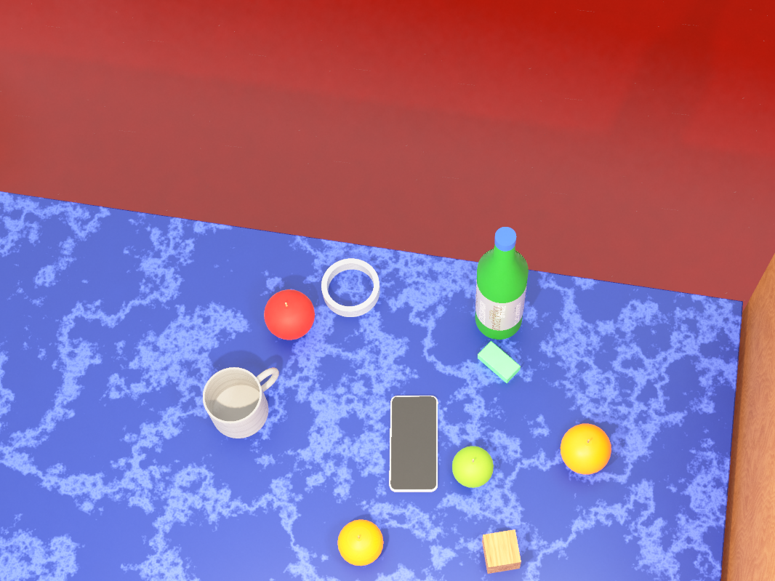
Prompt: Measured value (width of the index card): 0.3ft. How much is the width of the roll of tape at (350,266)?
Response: about 0.3ft

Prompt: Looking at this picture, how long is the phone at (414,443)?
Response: about 0.5ft

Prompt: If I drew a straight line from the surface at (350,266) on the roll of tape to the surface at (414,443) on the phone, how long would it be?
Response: about 1ft

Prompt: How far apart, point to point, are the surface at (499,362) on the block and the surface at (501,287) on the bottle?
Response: about 0.6ft

